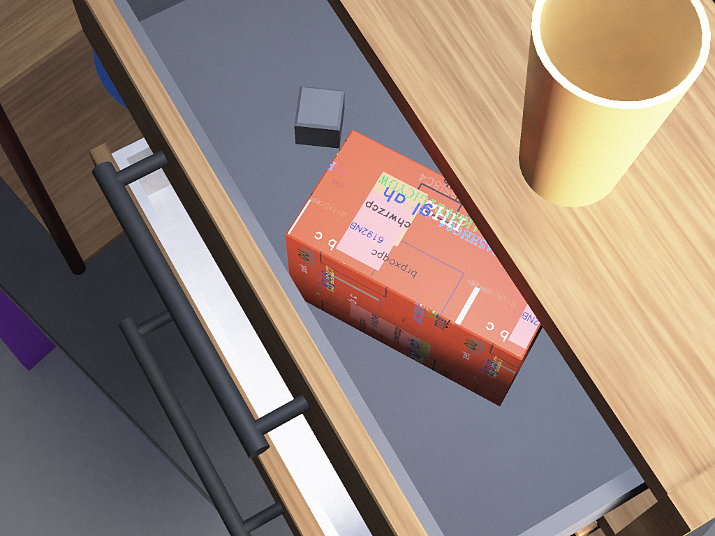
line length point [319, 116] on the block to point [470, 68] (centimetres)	10.5
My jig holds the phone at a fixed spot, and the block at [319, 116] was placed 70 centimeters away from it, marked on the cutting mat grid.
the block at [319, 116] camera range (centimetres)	70
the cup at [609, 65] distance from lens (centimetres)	56.3
